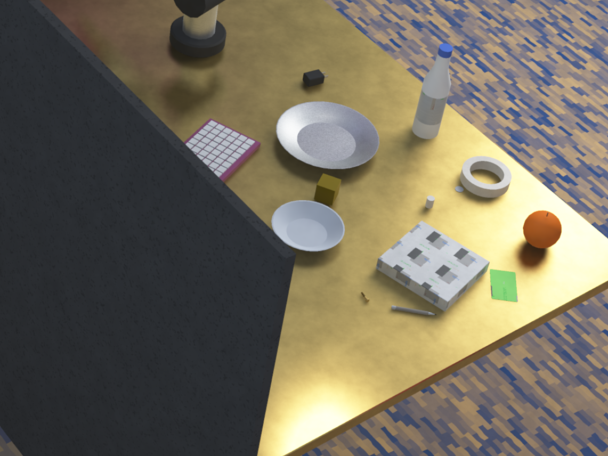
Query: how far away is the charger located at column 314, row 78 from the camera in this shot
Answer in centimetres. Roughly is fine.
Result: Around 349 cm.
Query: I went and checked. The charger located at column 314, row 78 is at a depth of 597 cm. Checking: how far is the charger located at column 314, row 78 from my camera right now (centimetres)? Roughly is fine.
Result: The stated value is 597 cm.
